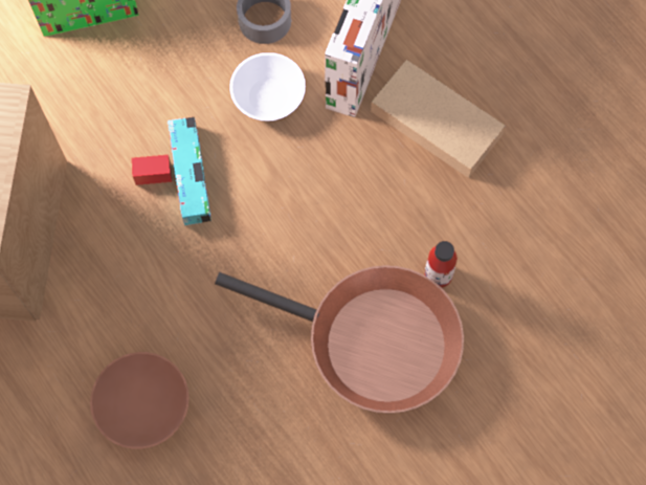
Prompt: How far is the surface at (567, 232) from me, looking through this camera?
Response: 2.1 metres.

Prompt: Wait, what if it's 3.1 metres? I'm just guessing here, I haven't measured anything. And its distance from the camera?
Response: 2.1 metres.

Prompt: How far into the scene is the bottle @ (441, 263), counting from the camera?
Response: 2 metres.

